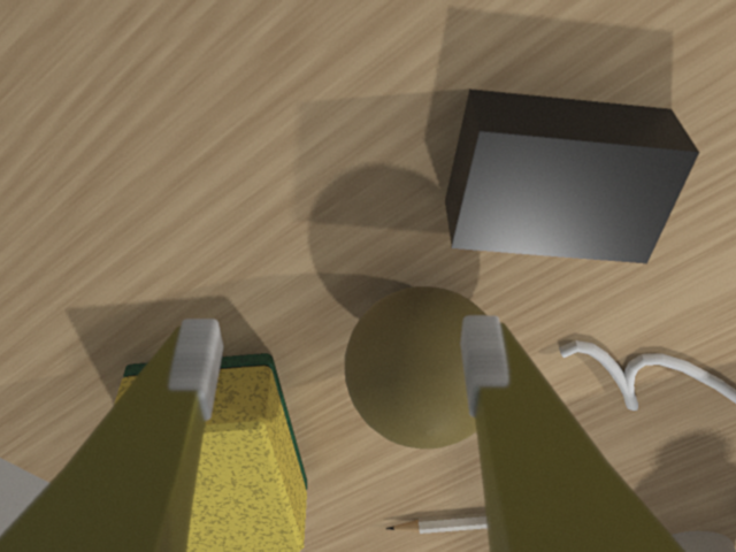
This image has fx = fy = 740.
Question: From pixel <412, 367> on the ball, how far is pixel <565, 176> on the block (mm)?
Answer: 75 millimeters

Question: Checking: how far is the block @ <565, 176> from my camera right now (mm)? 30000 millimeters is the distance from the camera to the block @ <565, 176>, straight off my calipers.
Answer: 30000 millimeters can't be right. It looks like about 214 millimeters.

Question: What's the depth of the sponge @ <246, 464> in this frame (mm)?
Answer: 285 millimeters

